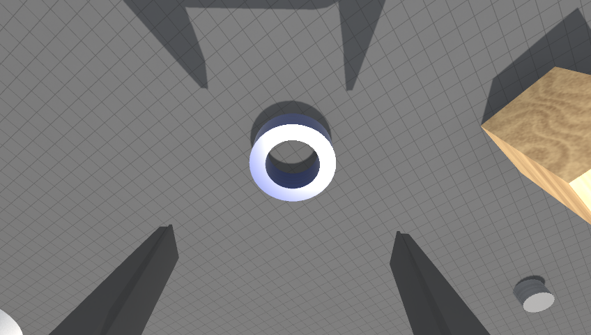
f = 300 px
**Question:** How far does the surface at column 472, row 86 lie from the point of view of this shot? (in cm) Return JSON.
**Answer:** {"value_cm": 17.5}

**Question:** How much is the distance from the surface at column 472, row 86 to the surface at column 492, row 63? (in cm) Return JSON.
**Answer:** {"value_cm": 1.5}

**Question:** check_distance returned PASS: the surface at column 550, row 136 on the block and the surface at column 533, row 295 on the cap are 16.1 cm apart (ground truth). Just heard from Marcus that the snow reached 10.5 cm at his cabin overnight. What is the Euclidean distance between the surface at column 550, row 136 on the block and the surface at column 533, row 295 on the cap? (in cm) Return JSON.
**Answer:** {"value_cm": 16.1}

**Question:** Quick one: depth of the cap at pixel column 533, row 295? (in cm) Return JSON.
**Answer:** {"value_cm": 23.8}

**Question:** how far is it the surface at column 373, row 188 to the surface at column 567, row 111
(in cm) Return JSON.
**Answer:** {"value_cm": 10.7}

